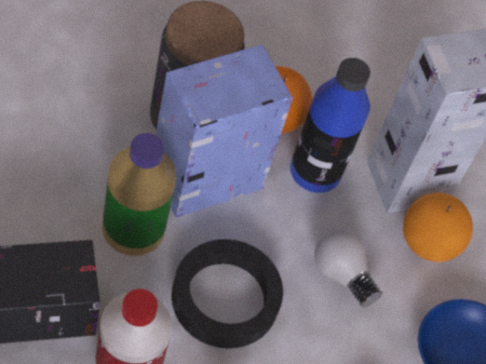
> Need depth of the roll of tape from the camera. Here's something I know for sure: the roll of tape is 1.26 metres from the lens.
1.26 metres
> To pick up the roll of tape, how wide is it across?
0.1 metres
